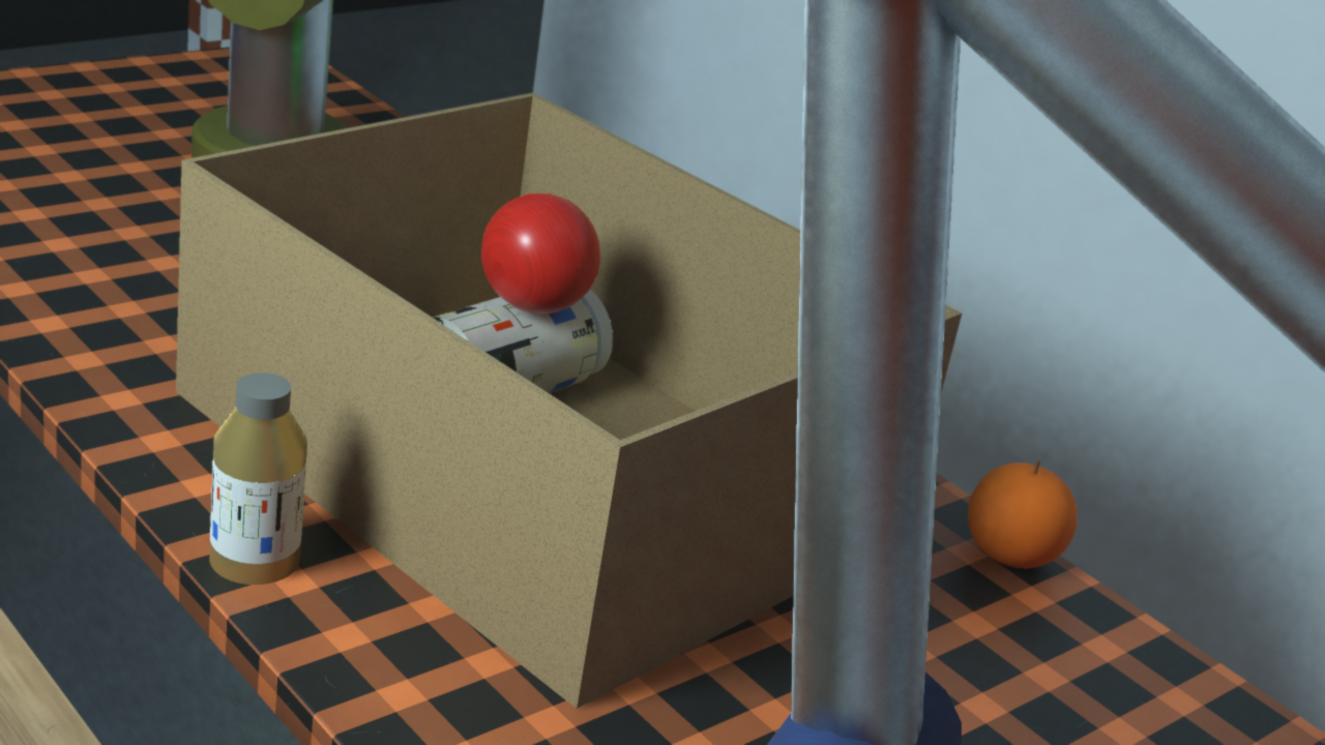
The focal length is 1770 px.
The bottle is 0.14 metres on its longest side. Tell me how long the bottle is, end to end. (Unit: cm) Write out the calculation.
Actual span = 14.0 cm, as given
There's nothing to calculate: the length is 14.0 cm.
